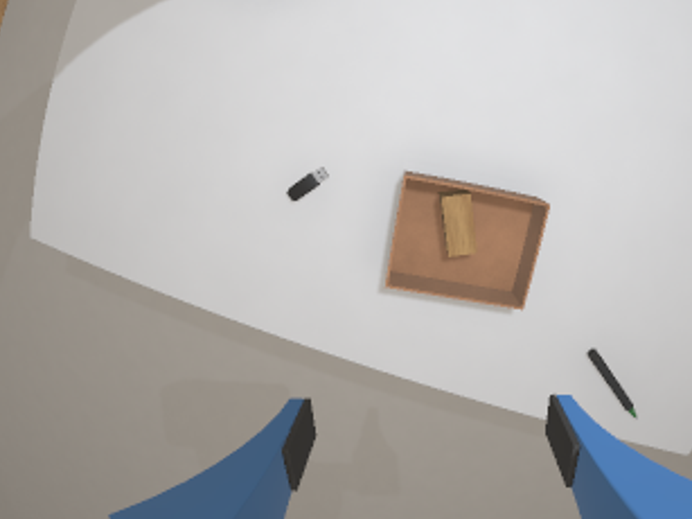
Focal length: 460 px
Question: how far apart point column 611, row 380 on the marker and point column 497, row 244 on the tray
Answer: about 21.9 cm

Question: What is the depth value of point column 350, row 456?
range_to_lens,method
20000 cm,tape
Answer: 20000 cm can't be right. It looks like about 147.2 cm.

